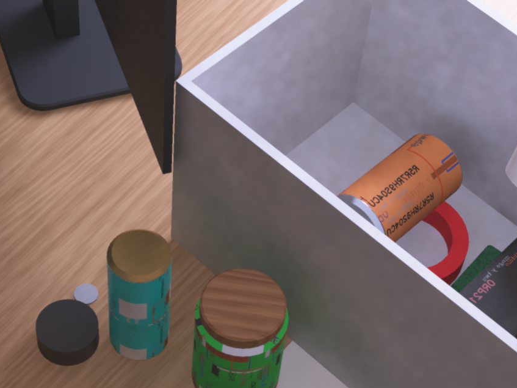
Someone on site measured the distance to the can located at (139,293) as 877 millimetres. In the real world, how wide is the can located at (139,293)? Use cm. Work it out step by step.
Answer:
Distance from the camera = 87.7 cm (your figure)
Endpoints: (108, 294), (169, 294)
Span in pixels = 169 − 108 = 61 px
Focal length ≈ 1370 px
Actual span = distance from the camera × span in pixels / focal length = 87.7 × 61 / 1370 = 3.9 cm
